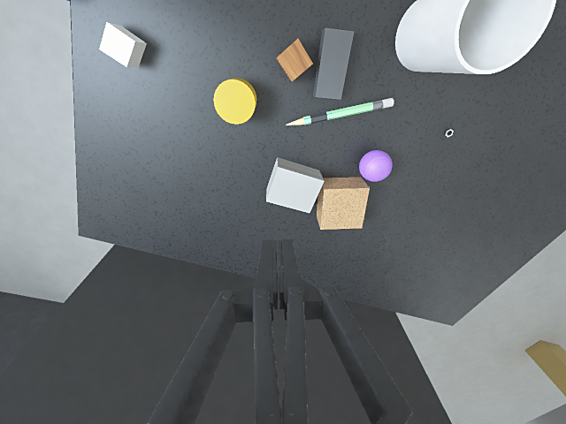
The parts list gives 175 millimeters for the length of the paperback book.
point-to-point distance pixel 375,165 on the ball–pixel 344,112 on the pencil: 79 millimeters
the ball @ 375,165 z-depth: 317 millimeters
